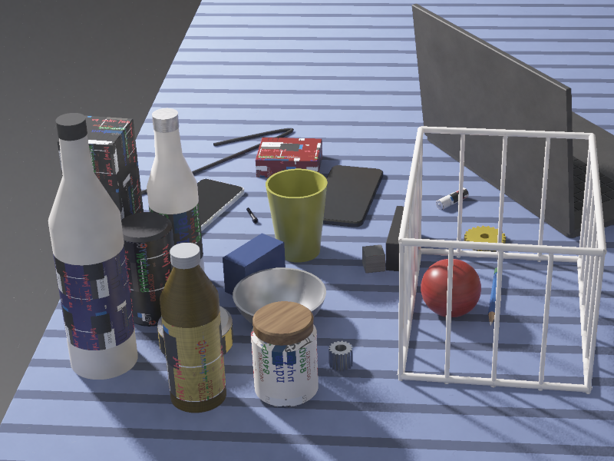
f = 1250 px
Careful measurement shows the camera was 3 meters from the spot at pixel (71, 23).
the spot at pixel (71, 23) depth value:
3 meters.
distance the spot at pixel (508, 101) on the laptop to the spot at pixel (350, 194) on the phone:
0.2 meters.
